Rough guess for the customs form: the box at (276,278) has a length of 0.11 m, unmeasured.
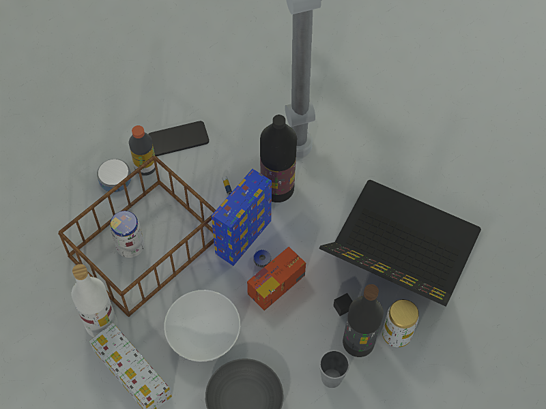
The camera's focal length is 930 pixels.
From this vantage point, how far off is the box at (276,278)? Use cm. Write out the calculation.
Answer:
Physical size ≈ 14.8 cm
Endpoints: (252, 298), (299, 258)
Size in pixels = sqrt((299 - 252)^2 + (298 - 258)^2) = 62 px
Distance = focal length * physical size / size in pixels = 930 * 14.8 / 62 = 222.0 cm
